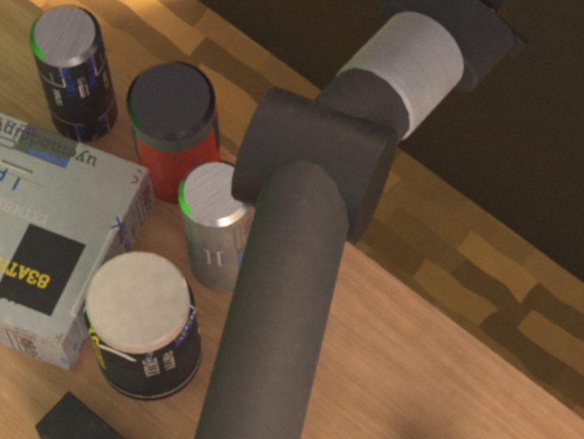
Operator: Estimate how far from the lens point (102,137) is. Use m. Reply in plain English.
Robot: Relative to the camera, point (102,137) sits at a depth of 1.6 m.
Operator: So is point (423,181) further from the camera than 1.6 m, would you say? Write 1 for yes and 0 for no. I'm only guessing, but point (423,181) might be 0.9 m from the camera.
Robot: 1
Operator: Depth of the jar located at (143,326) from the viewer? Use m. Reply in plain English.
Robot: The scene depth at the jar located at (143,326) is 1.4 m.
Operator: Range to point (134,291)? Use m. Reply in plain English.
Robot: In camera coordinates, point (134,291) has a depth of 1.4 m.
